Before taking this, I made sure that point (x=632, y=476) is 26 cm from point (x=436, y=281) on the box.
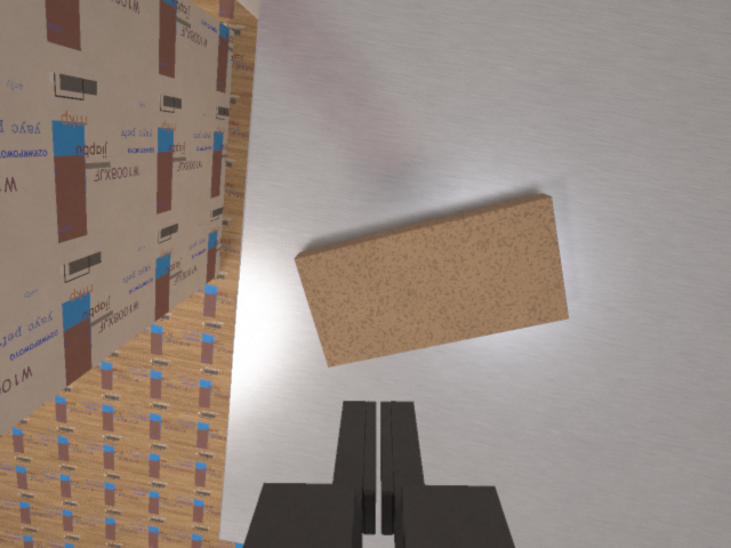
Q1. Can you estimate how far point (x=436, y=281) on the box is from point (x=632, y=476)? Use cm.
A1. The answer is 26 cm.

